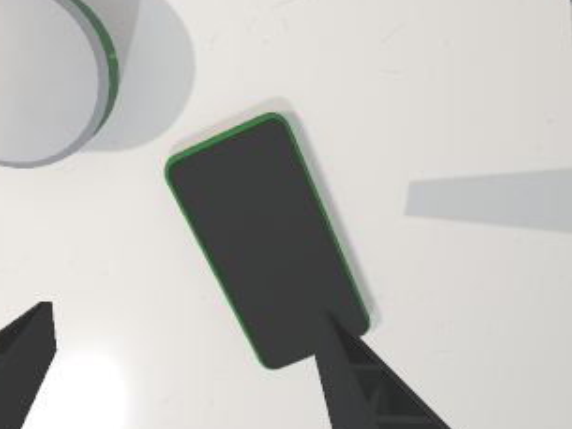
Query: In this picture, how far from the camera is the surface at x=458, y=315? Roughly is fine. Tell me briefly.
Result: Depth: 32 cm.
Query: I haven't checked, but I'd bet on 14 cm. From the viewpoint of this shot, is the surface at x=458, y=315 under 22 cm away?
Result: no
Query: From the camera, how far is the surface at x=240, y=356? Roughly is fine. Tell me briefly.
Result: 30 cm, roughly.
